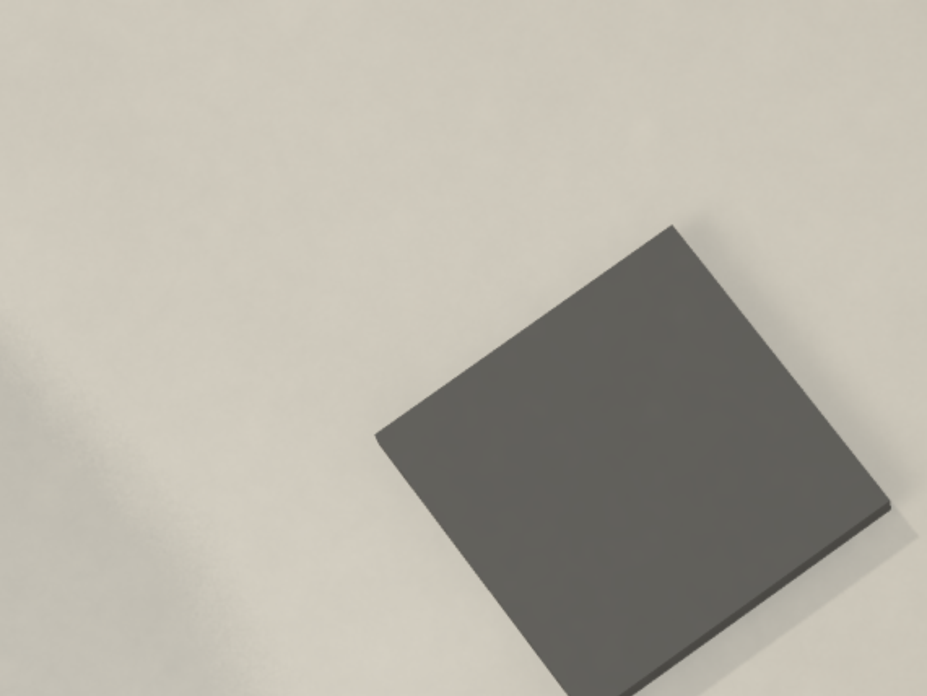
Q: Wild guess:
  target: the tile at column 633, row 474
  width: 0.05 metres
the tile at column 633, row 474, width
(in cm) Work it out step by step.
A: Depth: about 53.0 cm
Edges: (481, 581), (782, 364)
Apparent size = sqrt((782 - 481)^2 + (581 - 364)^2) = 371 px
Focal length: about 4210 px
Real size = depth * apparent size / focal length = 53.0 * 371 / 4210 = 4.7 cm
